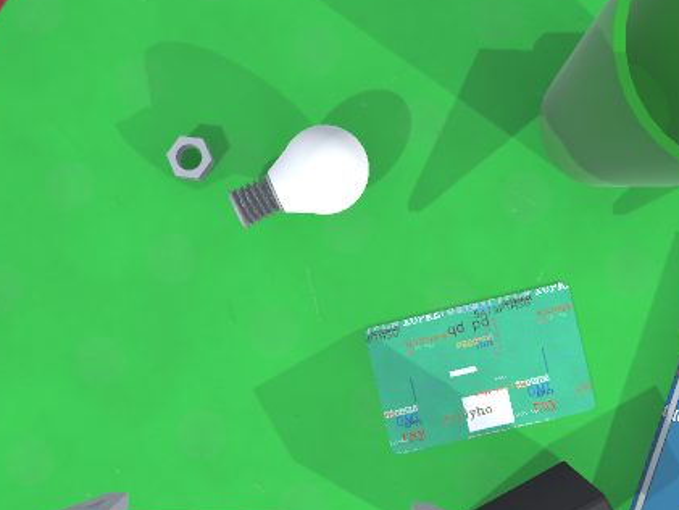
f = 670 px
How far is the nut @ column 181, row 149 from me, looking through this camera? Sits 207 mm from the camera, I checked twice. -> 207 mm.
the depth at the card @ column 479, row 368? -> About 210 mm.
